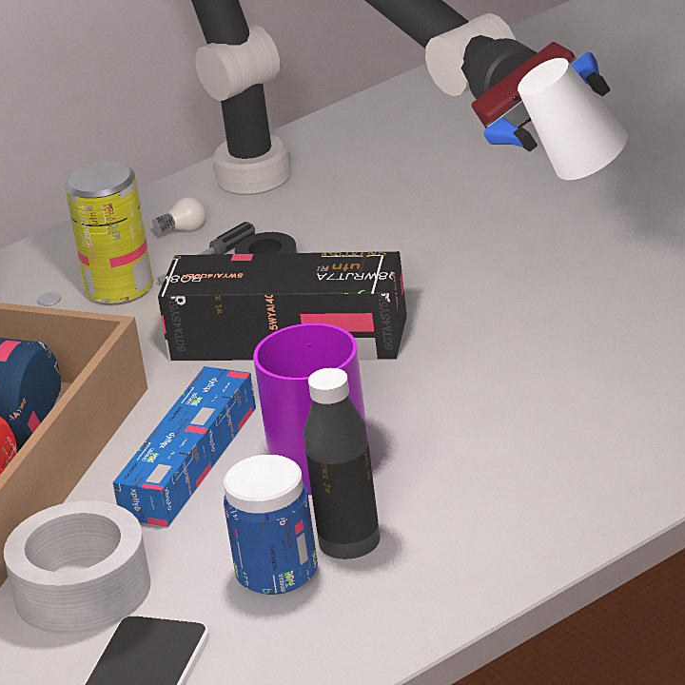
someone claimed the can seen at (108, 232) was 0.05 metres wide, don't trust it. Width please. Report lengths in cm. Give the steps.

Distance: about 226.6 cm
Edges: (75, 239), (143, 226)
Apparent size = sqrt((143 - 75)^2 + (239 - 226)^2) = 69 px
Focal length: about 2450 px
Actual size = distance * apparent size / focal length = 226.6 * 69 / 2450 = 6.4 cm
